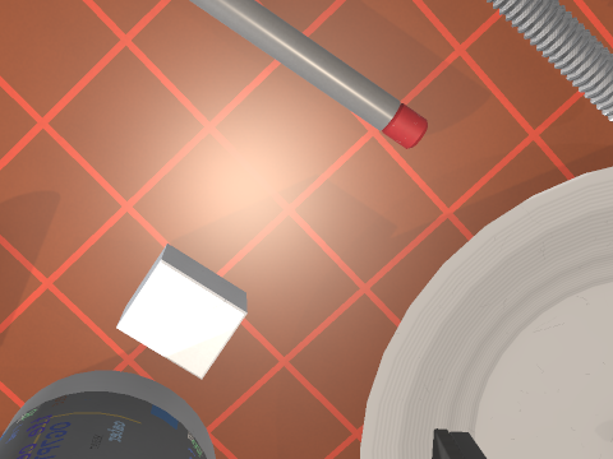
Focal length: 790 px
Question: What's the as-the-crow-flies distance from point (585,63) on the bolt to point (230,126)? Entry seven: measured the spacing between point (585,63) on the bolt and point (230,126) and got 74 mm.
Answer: 74 mm.

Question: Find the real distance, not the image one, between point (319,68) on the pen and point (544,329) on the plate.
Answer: ~79 mm.

